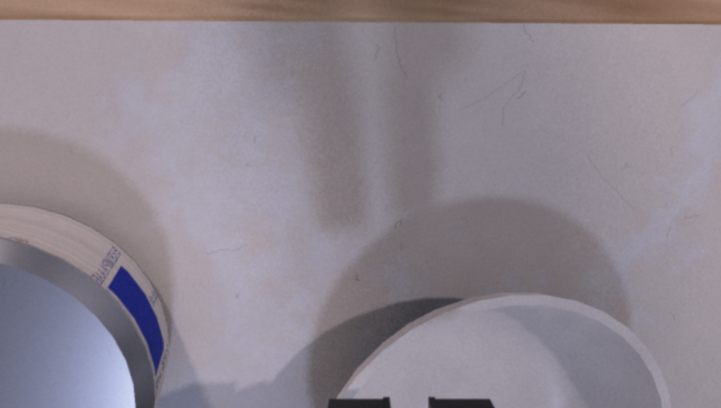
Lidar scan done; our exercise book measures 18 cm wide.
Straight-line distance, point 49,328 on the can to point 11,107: 6.1 cm.
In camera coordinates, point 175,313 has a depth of 17.5 cm.
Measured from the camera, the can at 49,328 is 13.4 cm away.
